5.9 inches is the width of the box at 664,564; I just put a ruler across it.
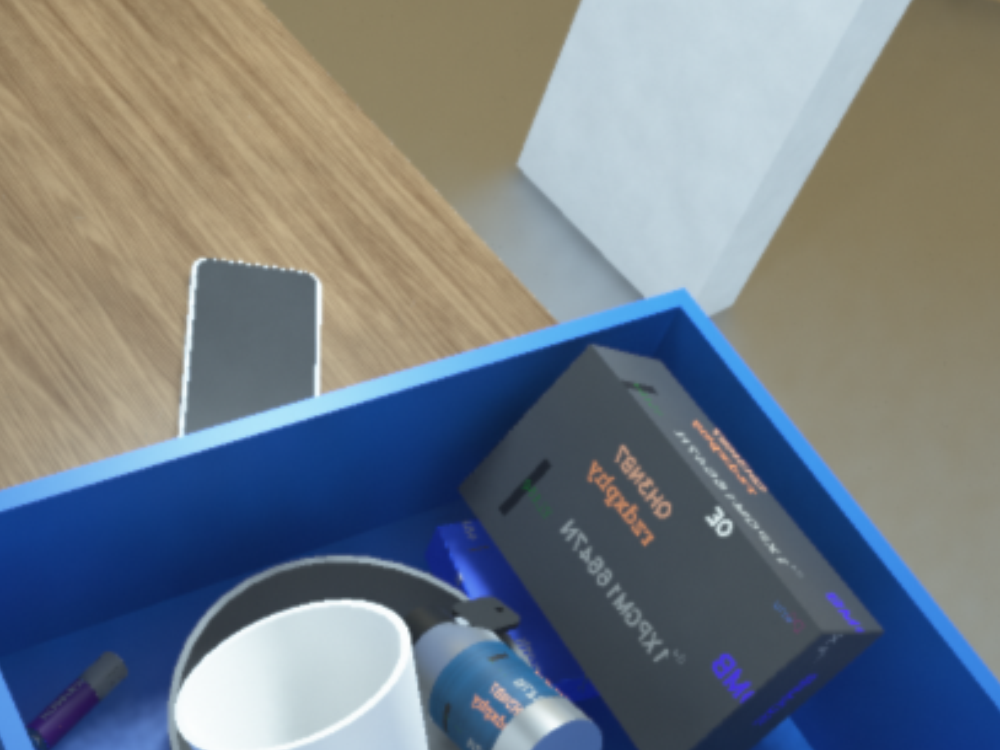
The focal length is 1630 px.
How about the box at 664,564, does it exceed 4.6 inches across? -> yes
